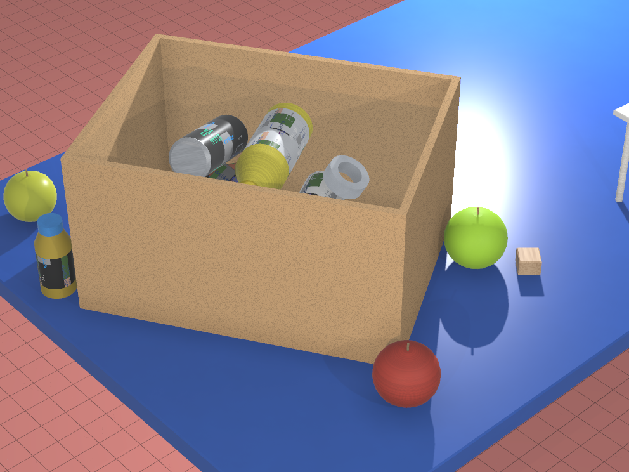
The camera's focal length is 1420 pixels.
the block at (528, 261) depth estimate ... 178 cm.
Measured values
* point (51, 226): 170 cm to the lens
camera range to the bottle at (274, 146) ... 170 cm.
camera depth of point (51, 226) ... 170 cm.
